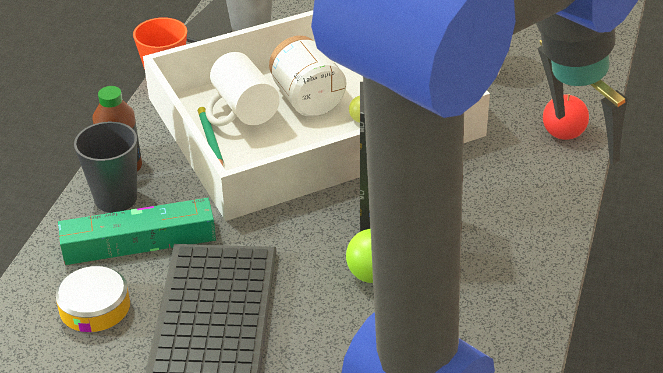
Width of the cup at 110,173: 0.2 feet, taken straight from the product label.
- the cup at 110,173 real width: 0.2 feet
